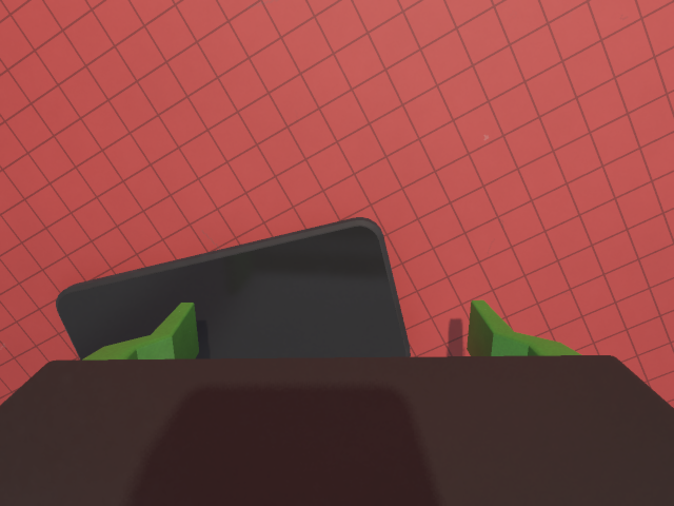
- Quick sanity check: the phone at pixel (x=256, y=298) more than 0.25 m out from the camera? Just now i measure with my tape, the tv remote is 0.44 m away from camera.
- no
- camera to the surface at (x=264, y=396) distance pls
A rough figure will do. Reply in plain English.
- Around 0.09 m.
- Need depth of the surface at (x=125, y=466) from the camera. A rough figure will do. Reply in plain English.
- Looks like 0.07 m.
